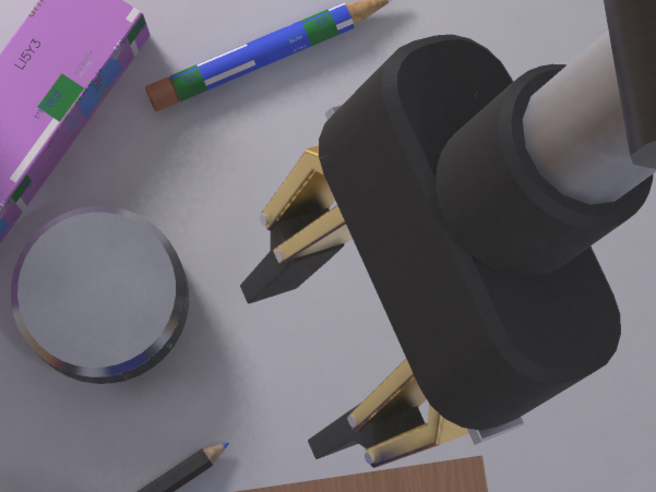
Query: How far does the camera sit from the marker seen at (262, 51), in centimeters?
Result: 105.4 centimetres
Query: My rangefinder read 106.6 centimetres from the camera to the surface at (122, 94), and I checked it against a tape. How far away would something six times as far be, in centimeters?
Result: 639.6 centimetres
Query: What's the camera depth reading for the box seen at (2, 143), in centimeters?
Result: 102.2 centimetres
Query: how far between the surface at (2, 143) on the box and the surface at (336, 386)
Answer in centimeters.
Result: 20.4 centimetres
